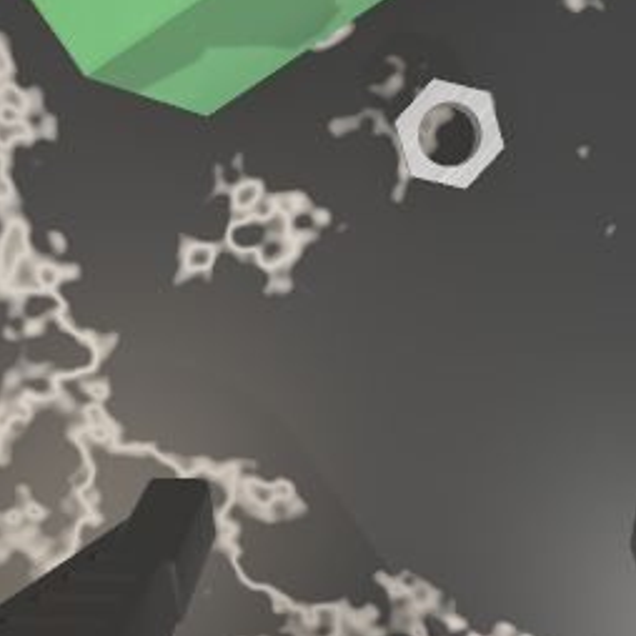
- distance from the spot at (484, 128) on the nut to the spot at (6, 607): 5.6 inches
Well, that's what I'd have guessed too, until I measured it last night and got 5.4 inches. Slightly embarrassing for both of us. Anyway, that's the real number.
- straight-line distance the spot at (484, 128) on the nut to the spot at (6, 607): 5.4 inches
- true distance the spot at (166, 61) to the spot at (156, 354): 3.8 inches
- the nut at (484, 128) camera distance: 6.6 inches
